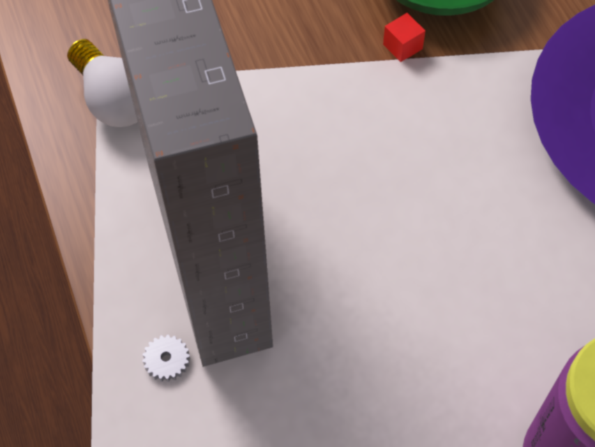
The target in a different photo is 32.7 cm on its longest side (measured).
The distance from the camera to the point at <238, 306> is 72.3 cm.
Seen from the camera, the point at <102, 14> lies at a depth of 96.8 cm.
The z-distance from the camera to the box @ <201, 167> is 56.2 cm.
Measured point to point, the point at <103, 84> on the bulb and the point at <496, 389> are 39.5 cm apart.
